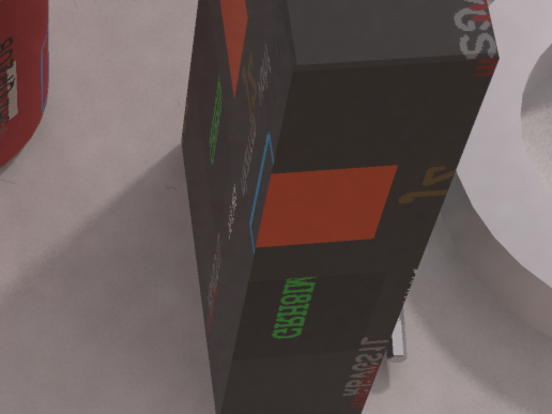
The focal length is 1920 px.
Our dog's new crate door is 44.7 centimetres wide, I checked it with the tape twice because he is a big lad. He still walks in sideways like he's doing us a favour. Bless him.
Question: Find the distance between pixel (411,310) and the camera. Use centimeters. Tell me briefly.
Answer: Somewhere near 50.9 centimetres.

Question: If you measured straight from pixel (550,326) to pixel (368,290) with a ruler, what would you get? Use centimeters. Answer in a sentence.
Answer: It comes to 9.8 centimetres.

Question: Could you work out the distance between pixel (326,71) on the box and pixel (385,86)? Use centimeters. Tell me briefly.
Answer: roughly 1.3 centimetres

